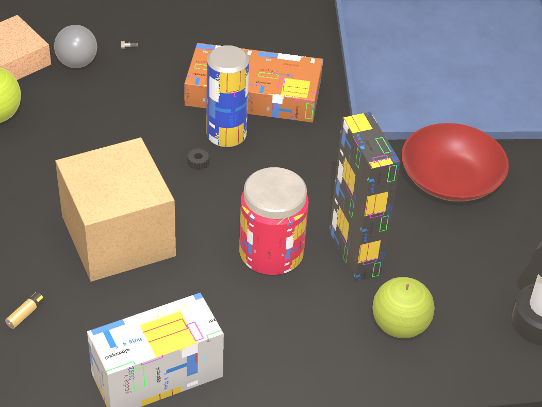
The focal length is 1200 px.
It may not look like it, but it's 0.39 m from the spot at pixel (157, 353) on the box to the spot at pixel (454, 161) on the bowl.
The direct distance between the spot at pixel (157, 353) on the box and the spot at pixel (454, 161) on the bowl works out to 0.39 m.
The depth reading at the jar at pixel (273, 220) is 1.01 m.
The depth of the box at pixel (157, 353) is 0.93 m.
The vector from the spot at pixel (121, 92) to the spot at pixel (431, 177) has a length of 0.32 m.
